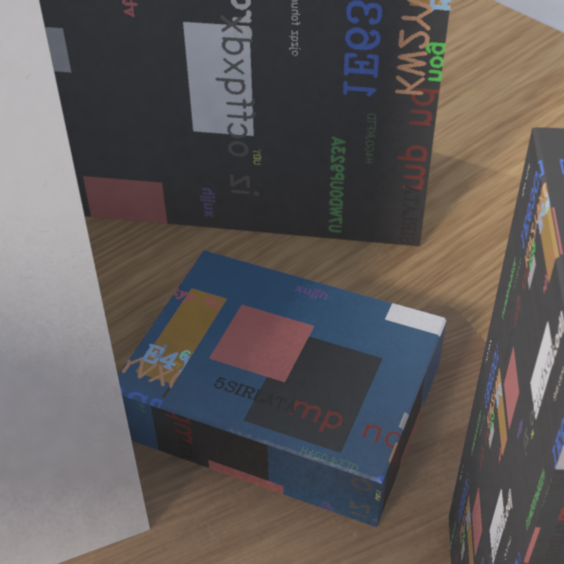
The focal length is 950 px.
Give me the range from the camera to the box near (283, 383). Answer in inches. approx. 11.8 inches
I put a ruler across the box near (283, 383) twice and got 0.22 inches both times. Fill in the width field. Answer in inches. Roughly 3.6 inches. The 0.22 inches figure must have the wrong number or unit.
